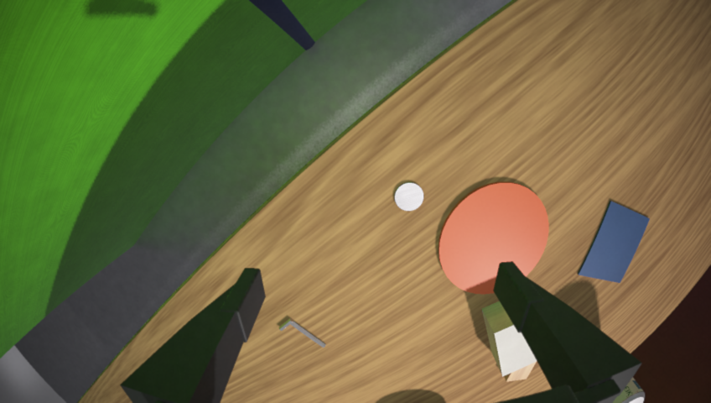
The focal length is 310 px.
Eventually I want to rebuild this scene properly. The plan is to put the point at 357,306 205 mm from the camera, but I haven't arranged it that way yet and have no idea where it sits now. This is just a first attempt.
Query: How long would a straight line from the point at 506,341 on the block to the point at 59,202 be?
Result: about 697 mm
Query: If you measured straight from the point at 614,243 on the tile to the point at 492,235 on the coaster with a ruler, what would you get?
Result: about 154 mm
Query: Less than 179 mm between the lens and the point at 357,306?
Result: no
